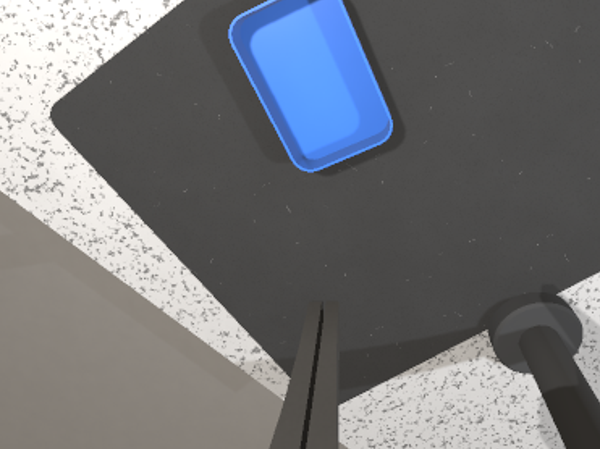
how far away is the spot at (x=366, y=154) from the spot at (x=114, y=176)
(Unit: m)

Approximately 0.231 metres.

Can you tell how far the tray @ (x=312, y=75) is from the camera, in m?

Approximately 0.359 metres.

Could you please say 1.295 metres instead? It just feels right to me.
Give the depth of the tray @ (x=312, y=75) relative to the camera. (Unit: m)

Approximately 0.359 metres.

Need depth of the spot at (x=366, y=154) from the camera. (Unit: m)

Approximately 0.388 metres.

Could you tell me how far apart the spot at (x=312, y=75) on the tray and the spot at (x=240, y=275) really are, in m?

Approximately 0.212 metres.

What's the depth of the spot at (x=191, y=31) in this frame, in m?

Approximately 0.359 metres.

